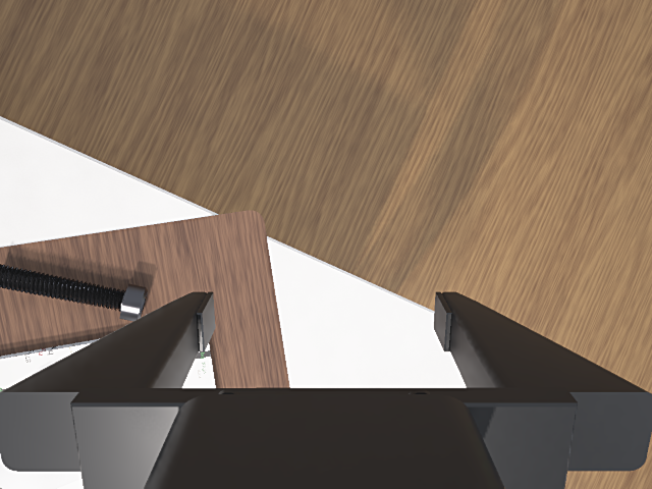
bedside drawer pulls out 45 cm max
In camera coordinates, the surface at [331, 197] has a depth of 121.4 cm.
